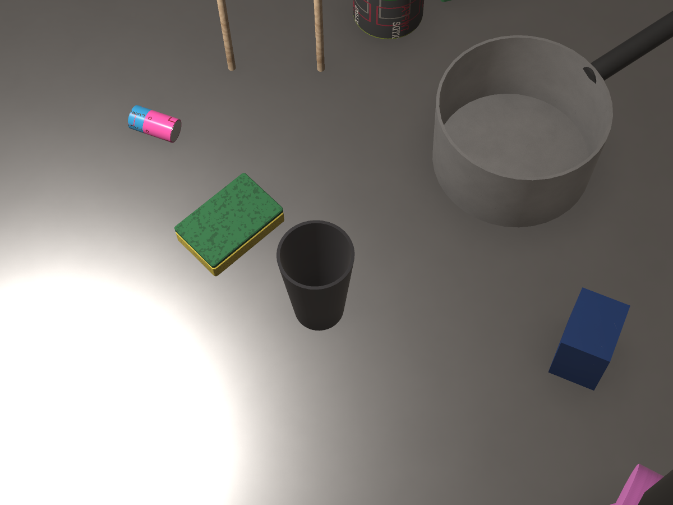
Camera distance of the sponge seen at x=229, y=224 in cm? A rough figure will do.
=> 107
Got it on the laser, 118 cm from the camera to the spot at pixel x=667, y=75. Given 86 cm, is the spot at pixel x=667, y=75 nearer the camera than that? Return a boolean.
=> false
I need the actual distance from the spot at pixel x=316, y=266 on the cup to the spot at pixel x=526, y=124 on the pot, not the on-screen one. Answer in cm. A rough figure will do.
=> 29
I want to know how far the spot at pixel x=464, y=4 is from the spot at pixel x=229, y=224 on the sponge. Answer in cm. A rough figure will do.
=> 39
